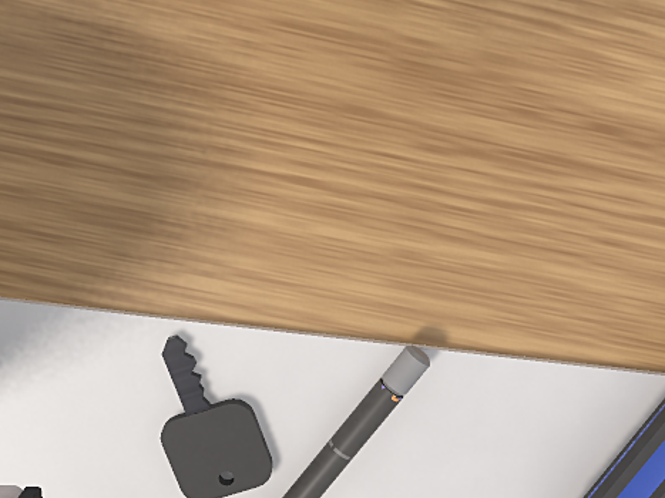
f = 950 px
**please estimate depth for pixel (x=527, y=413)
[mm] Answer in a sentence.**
That's 238 millimeters.

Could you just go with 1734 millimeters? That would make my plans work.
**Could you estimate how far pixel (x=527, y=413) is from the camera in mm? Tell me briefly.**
Depth: 238 millimeters.

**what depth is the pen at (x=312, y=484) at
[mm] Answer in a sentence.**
I'd estimate 235 millimeters.

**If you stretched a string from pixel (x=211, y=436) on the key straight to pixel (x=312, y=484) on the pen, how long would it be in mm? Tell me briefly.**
roughly 28 millimeters

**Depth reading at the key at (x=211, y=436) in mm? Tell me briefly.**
Depth: 237 millimeters.

